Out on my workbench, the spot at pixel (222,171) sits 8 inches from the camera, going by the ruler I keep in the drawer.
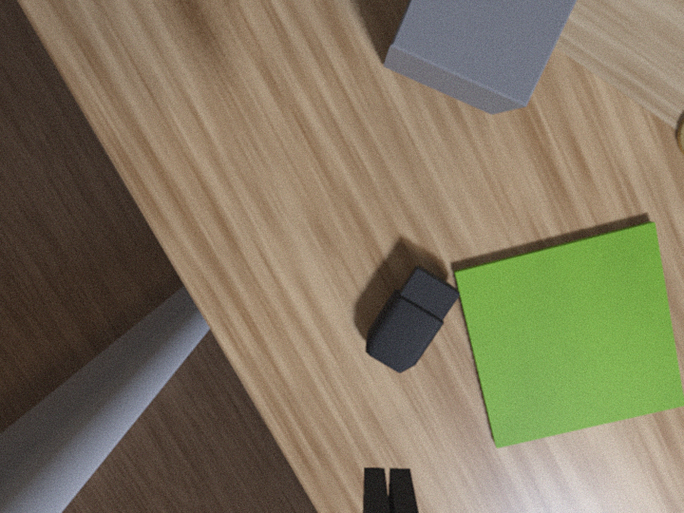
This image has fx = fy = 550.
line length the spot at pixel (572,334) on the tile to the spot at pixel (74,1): 9 inches
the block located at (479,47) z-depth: 6 inches
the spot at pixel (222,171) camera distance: 8 inches
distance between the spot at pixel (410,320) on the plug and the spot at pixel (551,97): 4 inches
